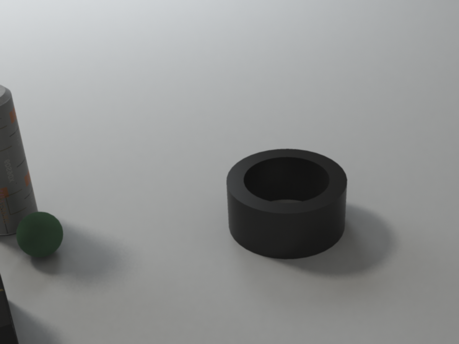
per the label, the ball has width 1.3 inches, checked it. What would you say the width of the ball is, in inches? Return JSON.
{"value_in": 1.3}
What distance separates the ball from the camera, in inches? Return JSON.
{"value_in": 20.2}
